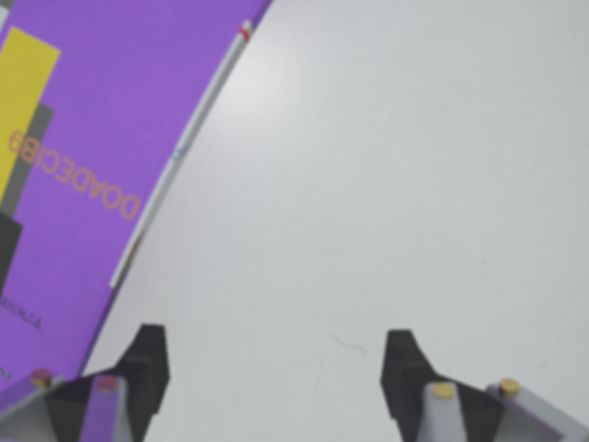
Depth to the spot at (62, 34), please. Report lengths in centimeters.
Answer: 8.2 centimeters
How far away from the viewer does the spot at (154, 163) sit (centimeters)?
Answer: 9.1 centimeters
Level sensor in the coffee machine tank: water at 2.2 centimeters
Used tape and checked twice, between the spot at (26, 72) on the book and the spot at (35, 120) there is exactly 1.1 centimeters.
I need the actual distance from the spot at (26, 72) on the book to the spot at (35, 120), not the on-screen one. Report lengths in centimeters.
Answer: 1.1 centimeters
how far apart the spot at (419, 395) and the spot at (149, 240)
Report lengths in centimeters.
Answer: 7.7 centimeters
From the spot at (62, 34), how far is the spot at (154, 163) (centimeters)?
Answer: 3.5 centimeters
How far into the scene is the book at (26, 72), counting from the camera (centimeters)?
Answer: 8.7 centimeters
